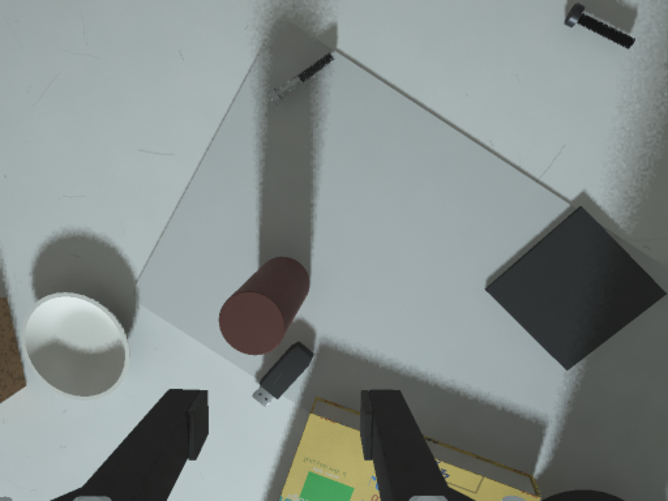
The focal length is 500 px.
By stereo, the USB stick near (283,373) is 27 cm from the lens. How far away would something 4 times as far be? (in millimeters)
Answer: Going by the figure you gave, it's 1080 mm.
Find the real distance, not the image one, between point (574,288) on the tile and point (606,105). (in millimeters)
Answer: It comes to 87 mm.
